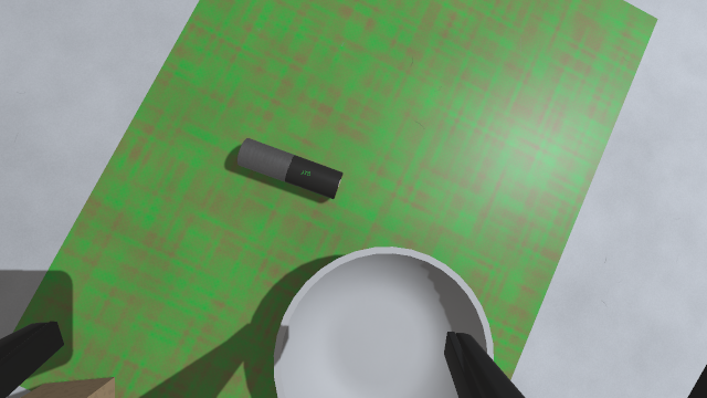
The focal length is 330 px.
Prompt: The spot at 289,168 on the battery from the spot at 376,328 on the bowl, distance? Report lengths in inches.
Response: 3.6

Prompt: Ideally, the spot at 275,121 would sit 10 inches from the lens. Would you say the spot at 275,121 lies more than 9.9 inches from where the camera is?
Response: no

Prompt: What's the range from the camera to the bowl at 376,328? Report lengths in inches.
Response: 6.6

